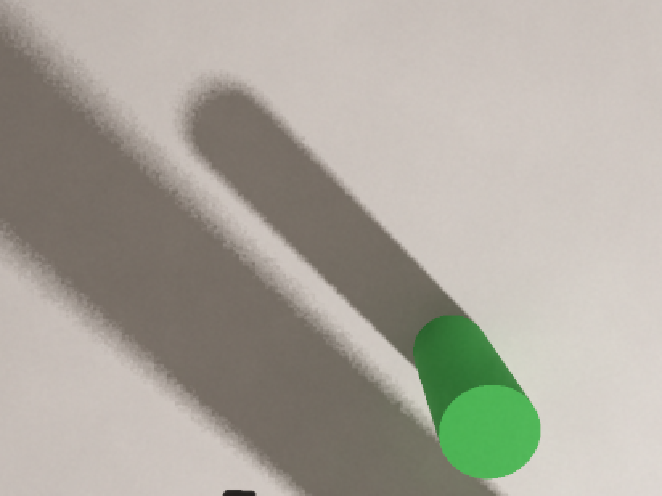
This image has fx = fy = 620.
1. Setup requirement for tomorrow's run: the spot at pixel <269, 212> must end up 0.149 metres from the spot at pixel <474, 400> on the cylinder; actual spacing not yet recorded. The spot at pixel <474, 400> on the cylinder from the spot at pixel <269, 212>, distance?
Approximately 0.128 metres
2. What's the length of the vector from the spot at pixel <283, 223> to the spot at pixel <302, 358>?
Approximately 0.067 metres
